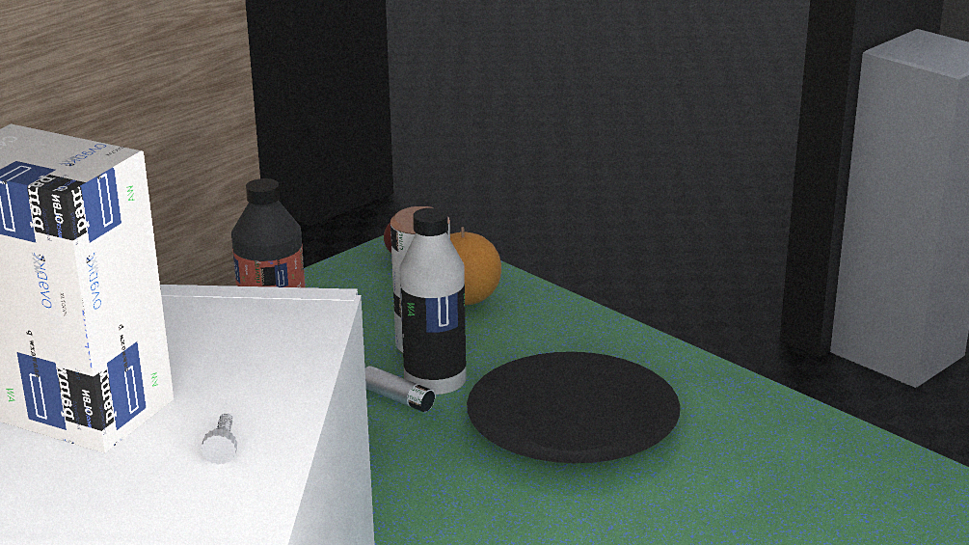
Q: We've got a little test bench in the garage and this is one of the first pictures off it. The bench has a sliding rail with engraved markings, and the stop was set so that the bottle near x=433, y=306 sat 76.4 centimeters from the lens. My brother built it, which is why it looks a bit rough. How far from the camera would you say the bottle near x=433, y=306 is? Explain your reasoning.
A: Depth ≈ 76.4 cm, as given
No estimate is needed, so the answer is 76.4 cm.
